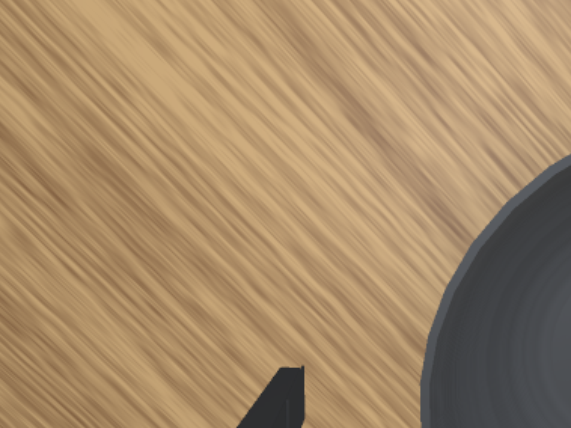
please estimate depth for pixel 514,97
16.5 cm
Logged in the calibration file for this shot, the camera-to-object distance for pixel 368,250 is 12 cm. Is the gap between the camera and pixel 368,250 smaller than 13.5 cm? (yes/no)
Yes
